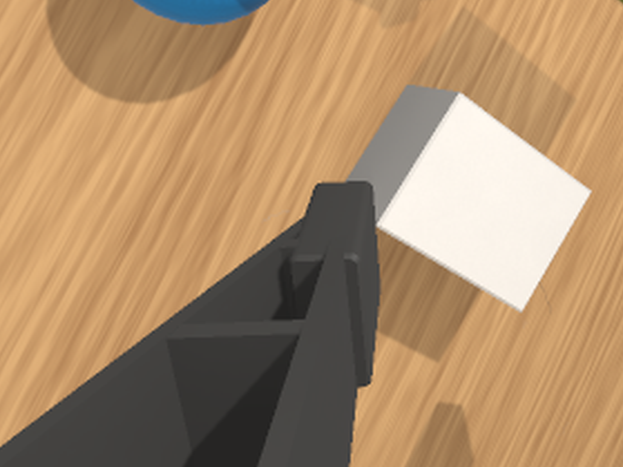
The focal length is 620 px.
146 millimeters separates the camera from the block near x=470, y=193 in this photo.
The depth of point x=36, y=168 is 159 millimeters.
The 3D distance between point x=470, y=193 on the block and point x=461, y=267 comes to 18 millimeters.
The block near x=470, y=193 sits 146 millimeters from the camera.
